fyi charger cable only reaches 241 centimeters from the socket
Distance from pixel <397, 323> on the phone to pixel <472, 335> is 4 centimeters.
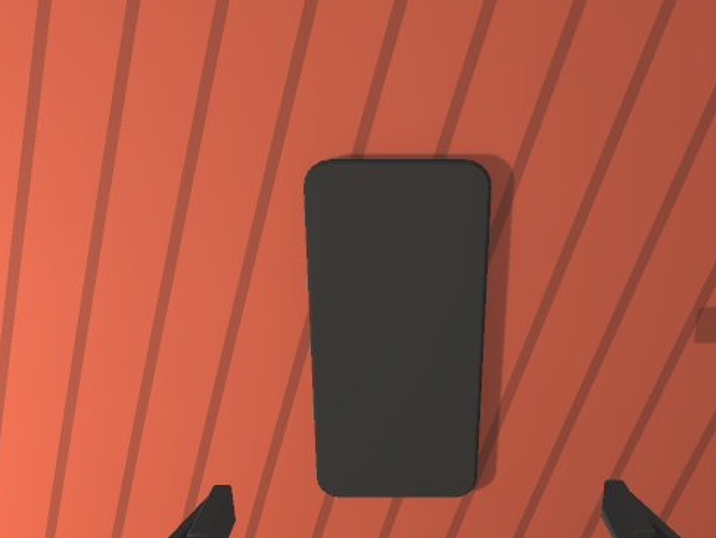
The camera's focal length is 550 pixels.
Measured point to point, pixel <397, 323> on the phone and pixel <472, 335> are 4 centimeters apart.
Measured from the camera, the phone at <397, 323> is 28 centimeters away.
